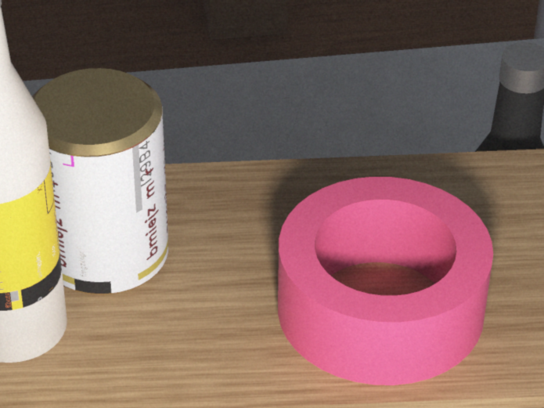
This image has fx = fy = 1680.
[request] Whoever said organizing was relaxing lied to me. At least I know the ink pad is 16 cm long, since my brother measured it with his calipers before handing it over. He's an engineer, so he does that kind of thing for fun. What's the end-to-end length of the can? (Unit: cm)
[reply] The longest visible dimension of the can is 12.5 cm.
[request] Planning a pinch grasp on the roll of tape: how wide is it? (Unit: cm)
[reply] The true width of the roll of tape is 11.1 cm.
